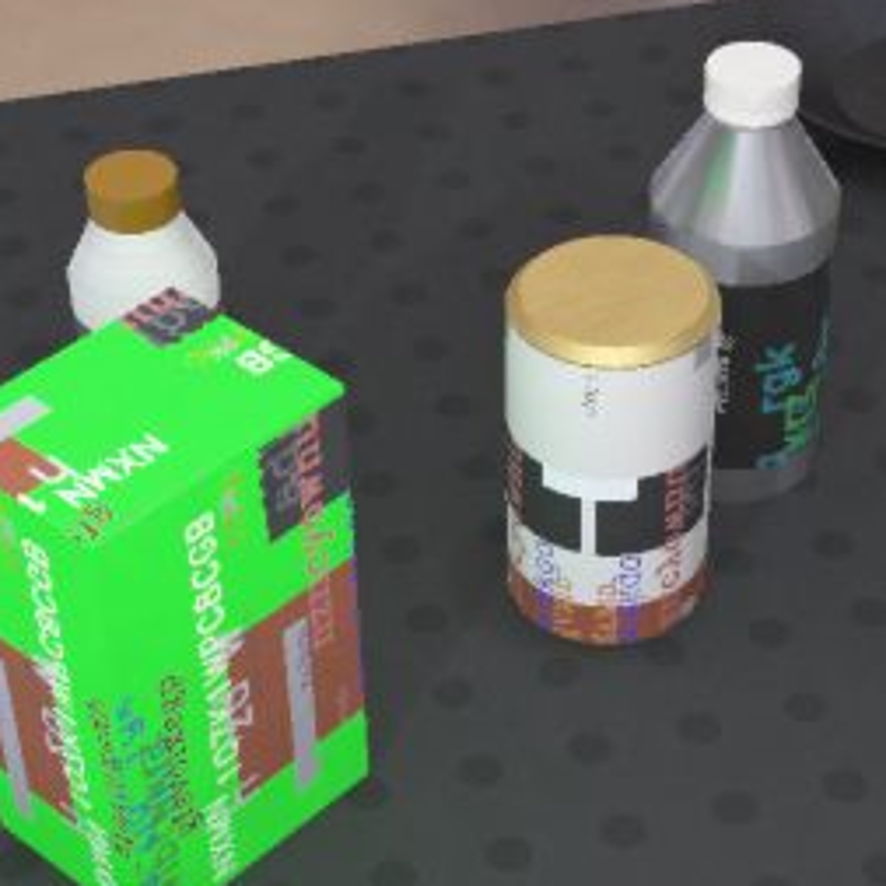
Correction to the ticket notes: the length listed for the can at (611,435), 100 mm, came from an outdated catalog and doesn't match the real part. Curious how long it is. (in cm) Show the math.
Depth ≈ 80.8 cm
Opposite edges: (612, 236), (612, 642)
Apparent size = 642 − 236 = 406 px
Focal length ≈ 2540 px
True size = depth × apparent size / focal length = 80.8 × 406 / 2540 = 12.9 cm
